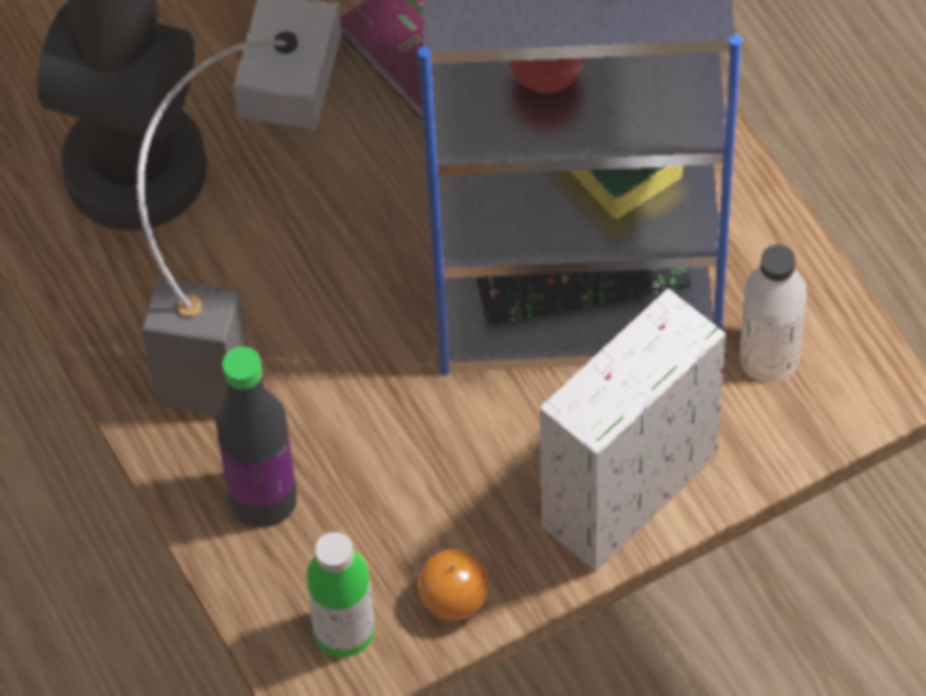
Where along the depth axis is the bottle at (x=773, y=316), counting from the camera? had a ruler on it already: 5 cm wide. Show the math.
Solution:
Physical size: about 5.0 cm, as given
Endpoints: (743, 310), (802, 315)
Size in pixels = sqrt((802 - 743)^2 + (315 - 310)^2) = 59 px
Focal length: about 3530 px
Distance = focal length * physical size / size in pixels = 3530 * 5.0 / 59 = 299.2 cm
